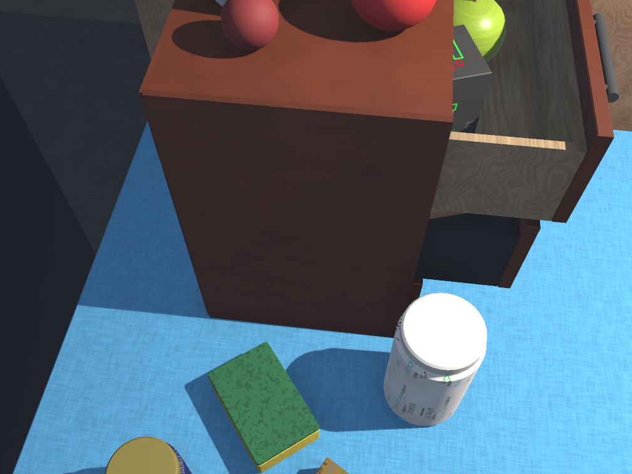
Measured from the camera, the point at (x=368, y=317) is 0.7 meters away.
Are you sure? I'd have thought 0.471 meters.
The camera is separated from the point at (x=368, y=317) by 0.7 meters.
